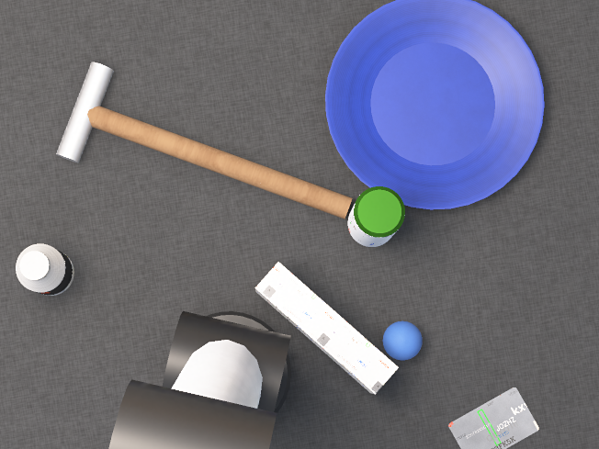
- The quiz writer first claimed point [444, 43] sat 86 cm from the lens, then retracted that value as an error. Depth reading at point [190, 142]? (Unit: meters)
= 1.71
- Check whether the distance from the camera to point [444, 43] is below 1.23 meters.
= no
